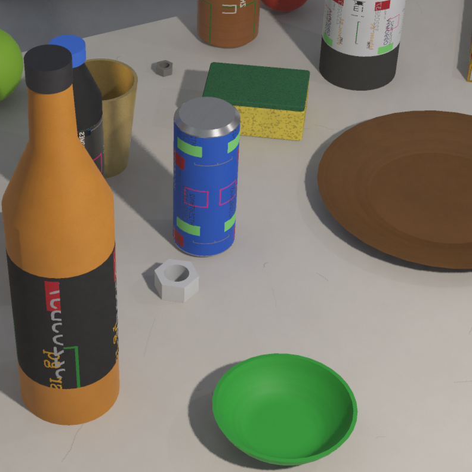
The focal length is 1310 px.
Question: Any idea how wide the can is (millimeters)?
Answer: 52mm.

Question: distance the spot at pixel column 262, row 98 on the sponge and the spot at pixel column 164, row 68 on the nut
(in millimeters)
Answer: 137mm.

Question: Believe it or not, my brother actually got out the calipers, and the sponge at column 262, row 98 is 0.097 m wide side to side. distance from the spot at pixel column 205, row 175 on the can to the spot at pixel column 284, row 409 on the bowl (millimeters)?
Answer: 199mm.

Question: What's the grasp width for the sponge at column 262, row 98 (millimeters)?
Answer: 97mm.

